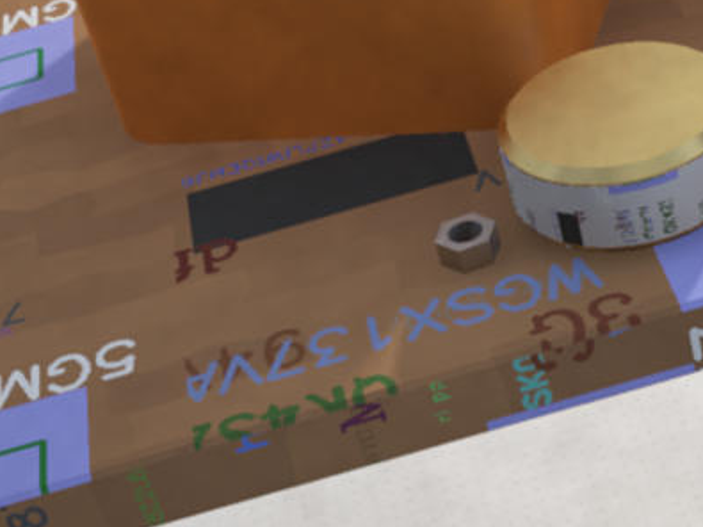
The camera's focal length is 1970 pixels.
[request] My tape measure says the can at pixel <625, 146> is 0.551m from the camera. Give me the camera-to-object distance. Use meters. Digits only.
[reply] 0.551
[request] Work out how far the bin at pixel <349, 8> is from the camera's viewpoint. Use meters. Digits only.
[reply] 0.616
